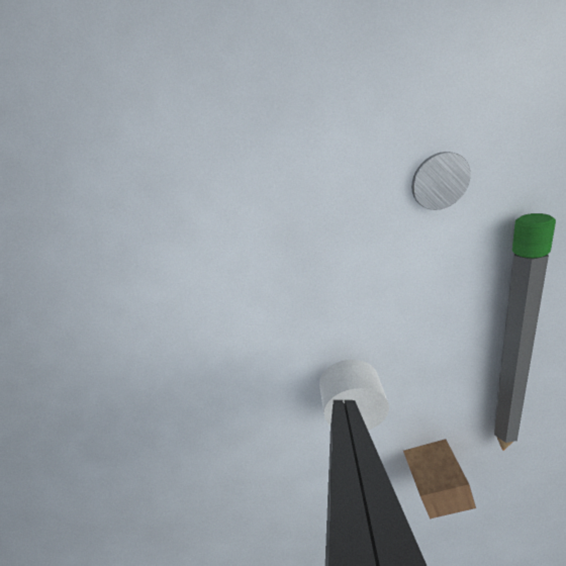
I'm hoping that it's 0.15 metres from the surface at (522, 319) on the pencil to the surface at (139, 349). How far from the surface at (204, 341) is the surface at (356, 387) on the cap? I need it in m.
0.066 metres
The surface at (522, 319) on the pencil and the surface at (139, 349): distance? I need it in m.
0.156 metres
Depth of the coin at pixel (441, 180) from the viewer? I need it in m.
0.103 metres
